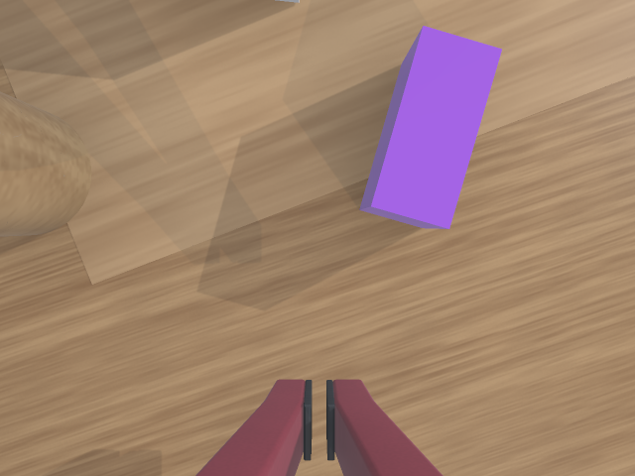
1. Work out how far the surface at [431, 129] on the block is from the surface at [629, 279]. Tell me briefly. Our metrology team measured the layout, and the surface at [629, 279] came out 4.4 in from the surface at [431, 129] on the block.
From what you told me, 4.4 in.
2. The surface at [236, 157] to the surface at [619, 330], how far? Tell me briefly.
I get 6.8 in.
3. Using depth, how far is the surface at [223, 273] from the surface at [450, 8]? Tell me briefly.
I get 5.5 in.
